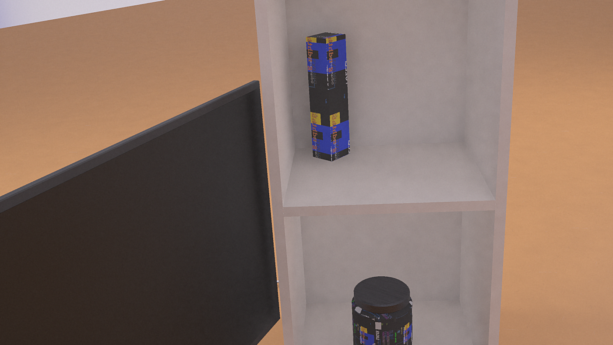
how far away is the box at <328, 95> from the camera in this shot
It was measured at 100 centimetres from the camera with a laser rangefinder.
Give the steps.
Distance from the camera ≈ 100.0 cm (from the question)
There's nothing to calculate: the depth is 100.0 cm.
